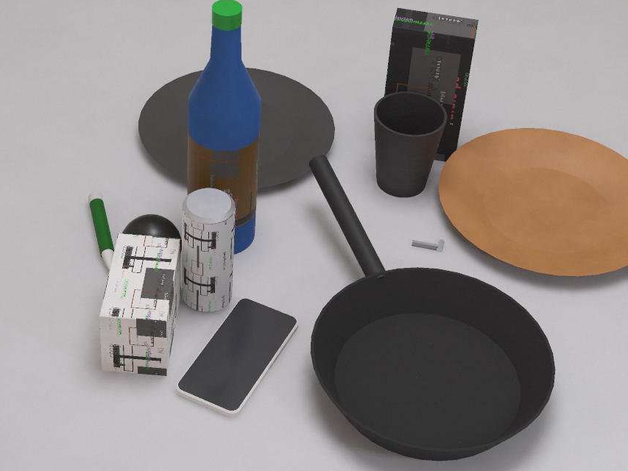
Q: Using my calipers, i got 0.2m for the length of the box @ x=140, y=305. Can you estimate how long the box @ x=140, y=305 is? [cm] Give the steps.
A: True size = 20.0 cm (from the question)
Answer: 20.0 cm
